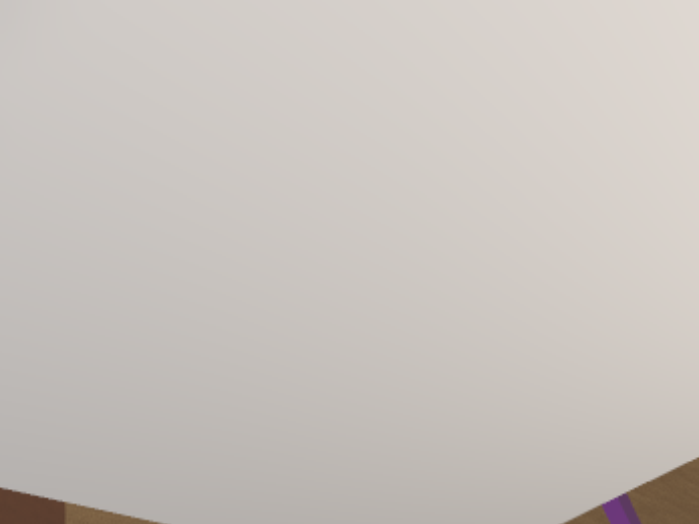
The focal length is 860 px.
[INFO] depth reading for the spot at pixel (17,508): 1615 millimetres
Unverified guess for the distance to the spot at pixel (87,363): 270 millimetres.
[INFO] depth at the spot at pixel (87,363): 493 millimetres
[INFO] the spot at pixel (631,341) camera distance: 634 millimetres
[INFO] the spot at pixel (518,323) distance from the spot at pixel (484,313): 33 millimetres
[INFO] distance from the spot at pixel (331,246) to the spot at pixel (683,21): 202 millimetres
